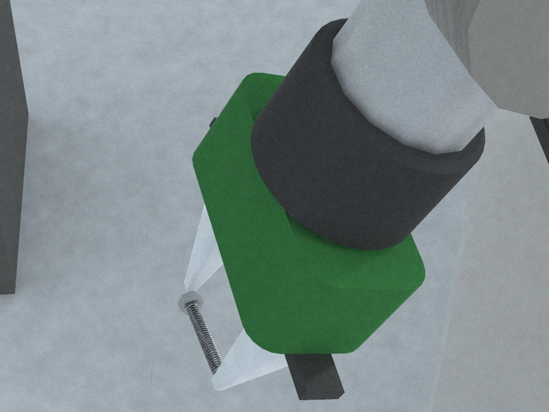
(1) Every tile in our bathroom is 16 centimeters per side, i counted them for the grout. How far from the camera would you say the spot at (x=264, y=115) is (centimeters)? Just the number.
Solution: 41.1
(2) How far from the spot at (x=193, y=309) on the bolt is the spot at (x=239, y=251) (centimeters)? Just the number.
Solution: 8.8
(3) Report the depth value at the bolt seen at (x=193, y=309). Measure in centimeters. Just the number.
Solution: 50.9
